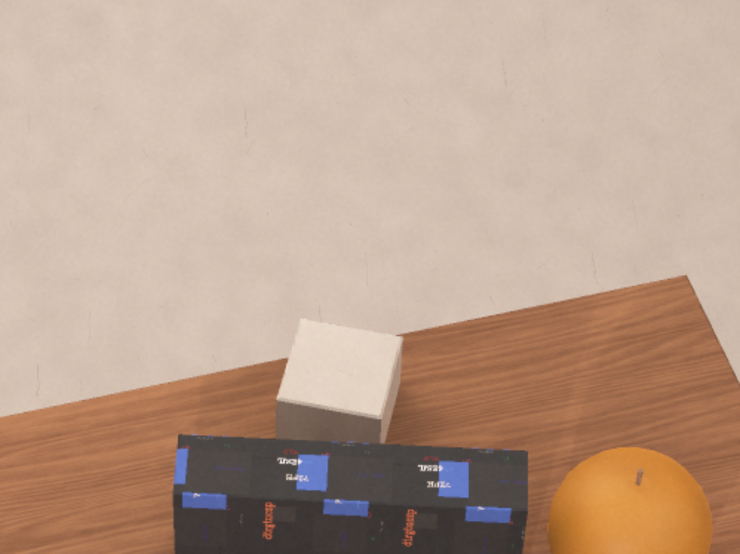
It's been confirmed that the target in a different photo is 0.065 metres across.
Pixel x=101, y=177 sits 2.5 metres from the camera.
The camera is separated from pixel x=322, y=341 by 1.43 metres.
